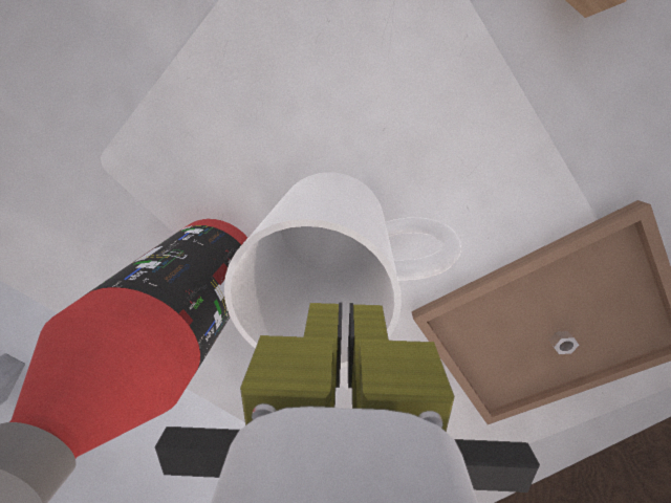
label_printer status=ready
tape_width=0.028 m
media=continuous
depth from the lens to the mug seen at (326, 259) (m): 0.243
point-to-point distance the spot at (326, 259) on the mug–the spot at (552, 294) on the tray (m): 0.176
